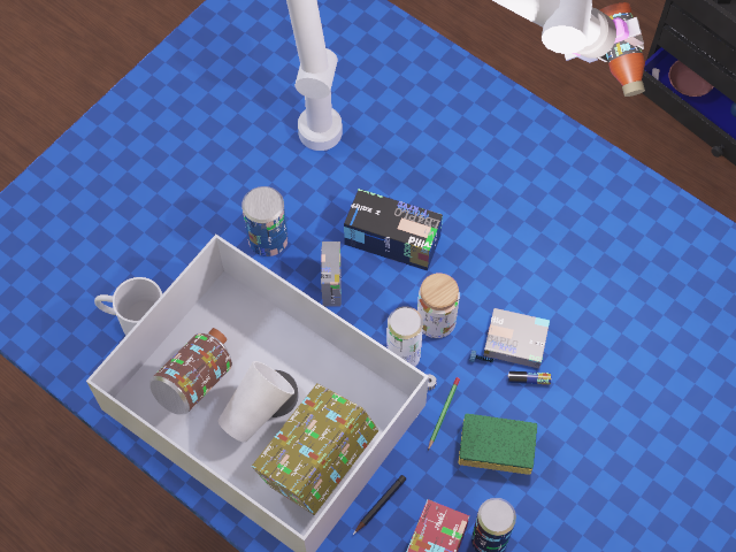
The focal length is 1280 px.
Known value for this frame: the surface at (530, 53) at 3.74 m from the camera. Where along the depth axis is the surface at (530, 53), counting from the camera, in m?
3.74 m
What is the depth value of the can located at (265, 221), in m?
Around 2.37 m
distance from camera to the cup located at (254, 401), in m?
Around 2.26 m
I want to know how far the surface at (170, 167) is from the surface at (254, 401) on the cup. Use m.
Around 0.59 m
